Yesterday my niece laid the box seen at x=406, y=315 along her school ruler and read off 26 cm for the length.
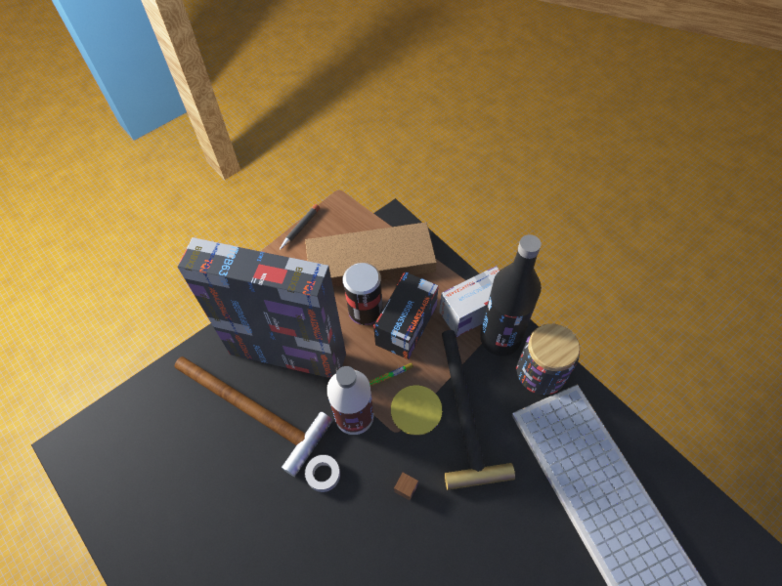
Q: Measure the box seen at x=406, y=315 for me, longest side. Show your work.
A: True span ≈ 26.0 cm (given)
So the length is 26.0 cm.
